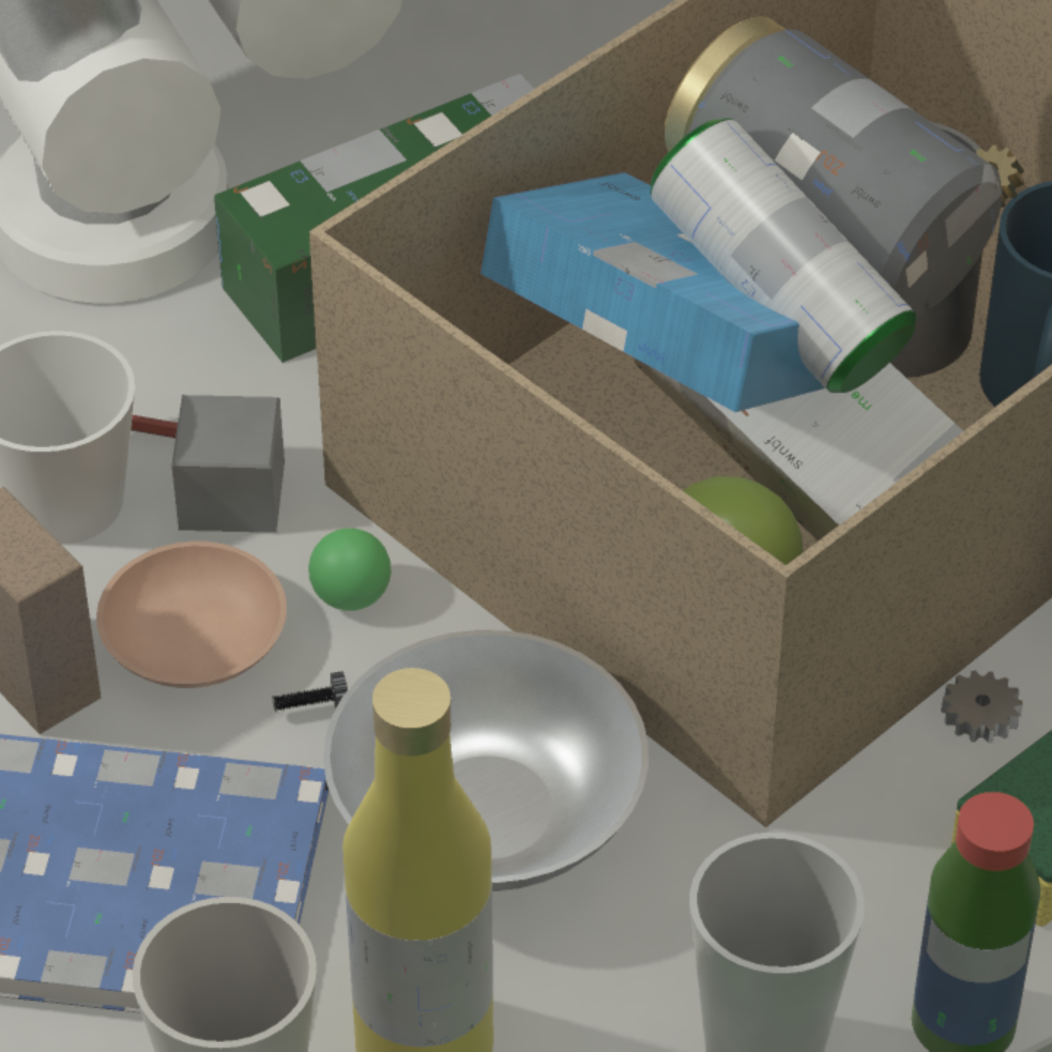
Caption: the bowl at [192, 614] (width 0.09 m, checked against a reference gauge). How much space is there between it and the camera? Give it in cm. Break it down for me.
Actual size = 9.0 cm, as given
Endpoints: (97, 615), (285, 615)
Size in the image = 285 - 97 = 188 px
Focal length ≈ 3450 px
Depth = focal length · actual size / size in the image = 3450 · 9.0 / 188 = 165.2 cm
